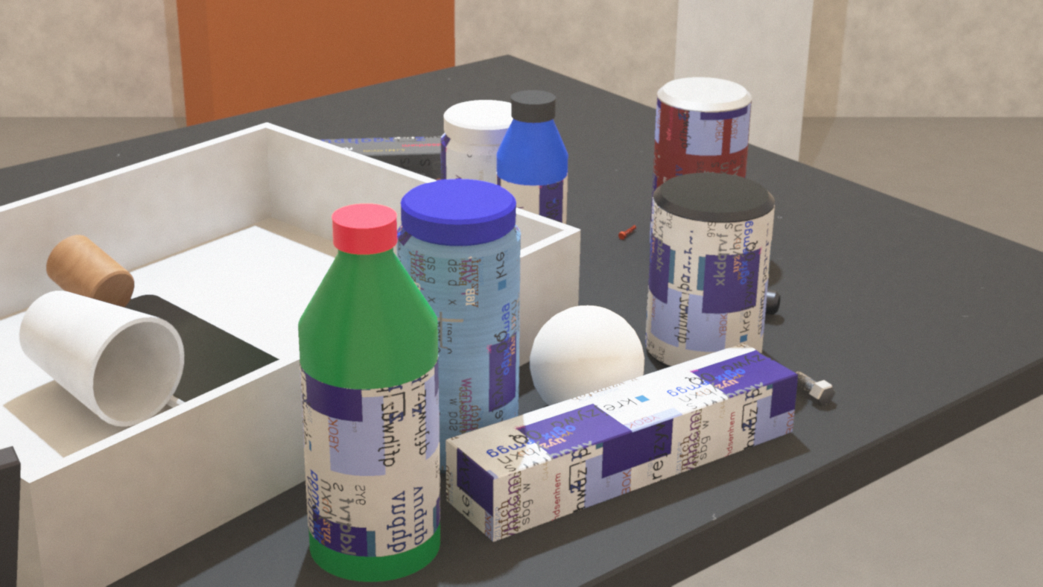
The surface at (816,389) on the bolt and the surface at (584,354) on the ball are 15.4 cm apart.
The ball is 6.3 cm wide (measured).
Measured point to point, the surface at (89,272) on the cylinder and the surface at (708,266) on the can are 38.7 cm apart.
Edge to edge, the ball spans 6.3 cm.
